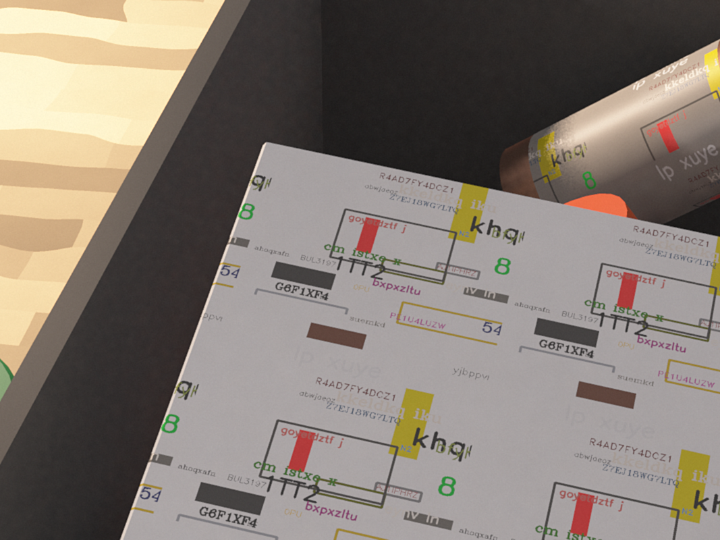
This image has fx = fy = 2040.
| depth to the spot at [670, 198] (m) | 0.842 |
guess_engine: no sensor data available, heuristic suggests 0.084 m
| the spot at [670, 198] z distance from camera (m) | 0.842 |
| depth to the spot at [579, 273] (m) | 0.541 |
